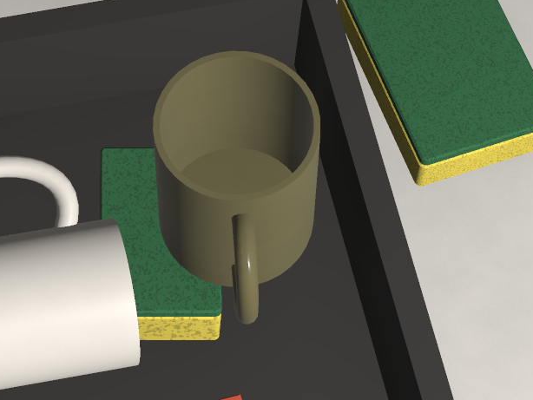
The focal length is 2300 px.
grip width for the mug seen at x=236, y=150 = 0.071 m.
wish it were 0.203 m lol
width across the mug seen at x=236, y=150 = 0.071 m.
